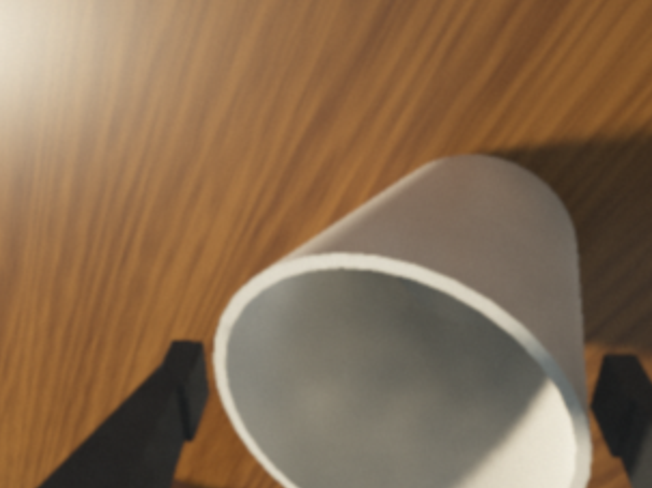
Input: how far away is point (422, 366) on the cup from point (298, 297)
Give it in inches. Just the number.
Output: 2.2
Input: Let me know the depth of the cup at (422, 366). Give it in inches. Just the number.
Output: 8.3
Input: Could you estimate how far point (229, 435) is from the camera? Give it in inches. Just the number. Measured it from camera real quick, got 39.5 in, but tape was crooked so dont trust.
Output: 12.7
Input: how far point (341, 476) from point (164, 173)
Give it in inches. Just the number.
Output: 5.3
